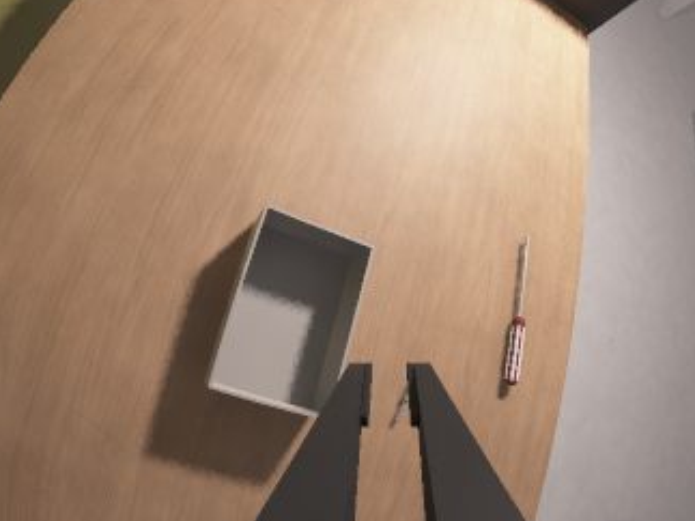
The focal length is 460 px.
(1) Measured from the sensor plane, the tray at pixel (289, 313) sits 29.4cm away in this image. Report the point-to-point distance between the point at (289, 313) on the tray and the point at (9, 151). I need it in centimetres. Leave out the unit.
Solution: 22
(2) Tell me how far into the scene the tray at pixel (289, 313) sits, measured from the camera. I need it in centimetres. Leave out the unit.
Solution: 29.4
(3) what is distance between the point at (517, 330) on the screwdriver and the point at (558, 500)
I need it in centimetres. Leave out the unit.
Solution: 90.2
